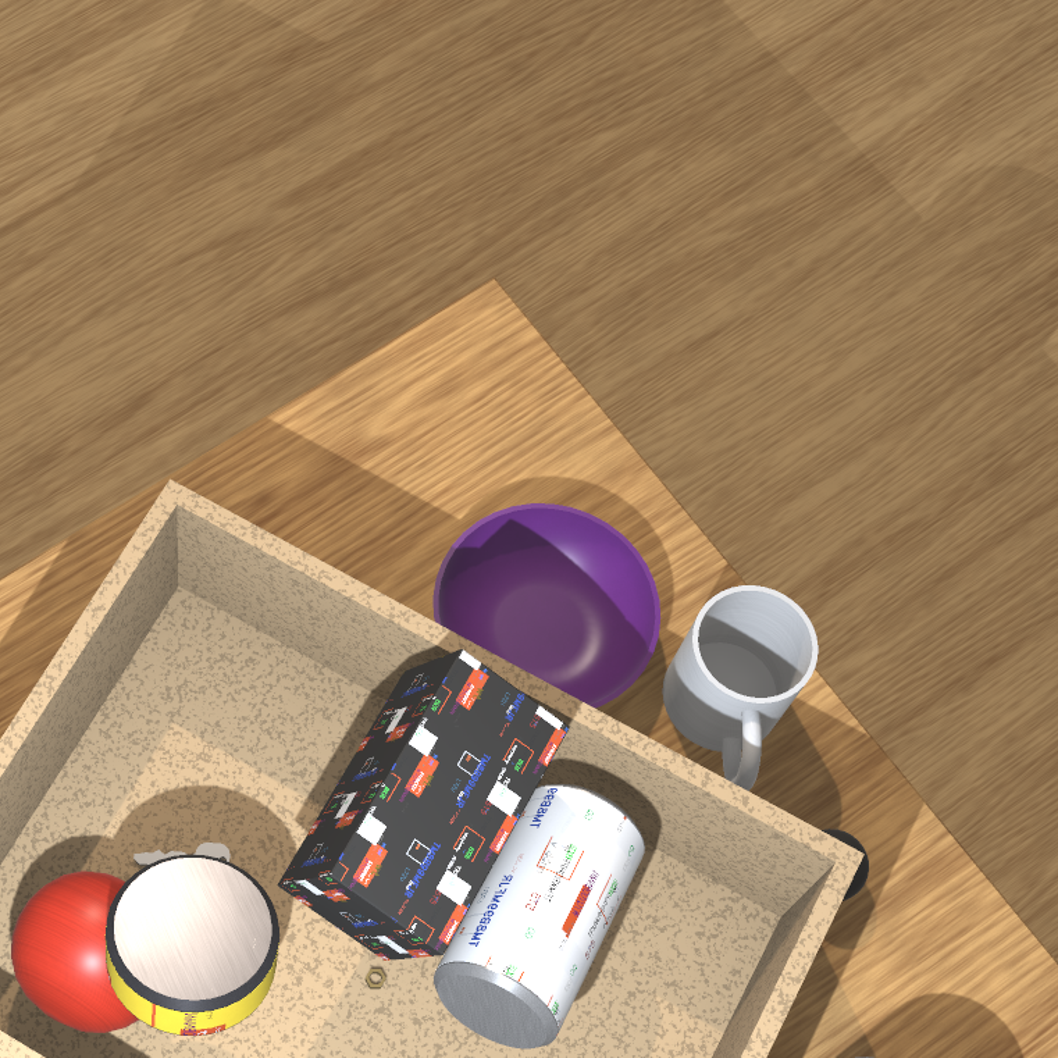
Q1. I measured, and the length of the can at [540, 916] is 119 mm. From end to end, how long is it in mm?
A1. 119 mm

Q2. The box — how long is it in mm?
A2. 131 mm

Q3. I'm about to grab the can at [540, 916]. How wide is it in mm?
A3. 57 mm

